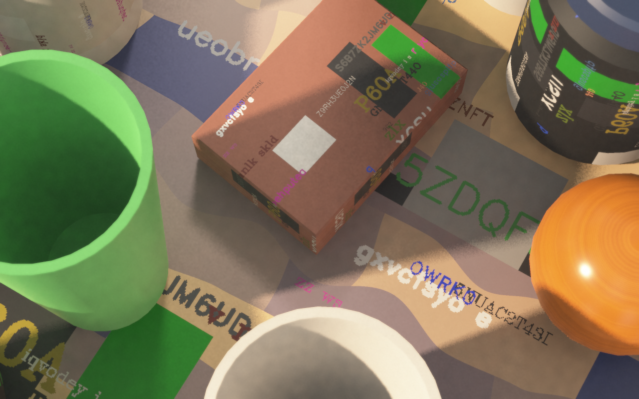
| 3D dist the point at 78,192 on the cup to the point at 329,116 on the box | 9 cm. |
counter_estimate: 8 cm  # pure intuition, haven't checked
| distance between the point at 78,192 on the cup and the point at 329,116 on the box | 9 cm. |
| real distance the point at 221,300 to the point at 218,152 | 5 cm. |
